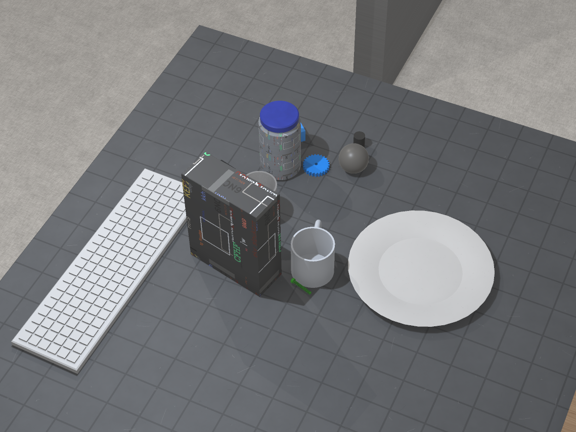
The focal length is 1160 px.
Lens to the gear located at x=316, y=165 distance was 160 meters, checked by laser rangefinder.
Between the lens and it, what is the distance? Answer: That 160 meters doesn't fit this picture. I'd estimate 2.19 meters.
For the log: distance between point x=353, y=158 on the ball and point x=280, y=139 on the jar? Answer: About 0.15 meters
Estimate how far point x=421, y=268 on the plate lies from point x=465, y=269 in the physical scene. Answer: About 0.08 meters
